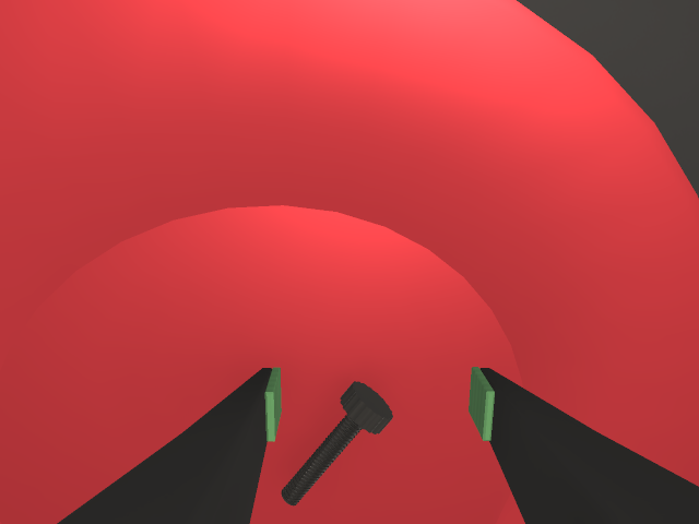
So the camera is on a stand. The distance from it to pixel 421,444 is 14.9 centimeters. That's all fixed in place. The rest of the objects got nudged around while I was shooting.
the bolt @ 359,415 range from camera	12.7 centimeters.
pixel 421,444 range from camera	14.9 centimeters.
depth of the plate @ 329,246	12.7 centimeters.
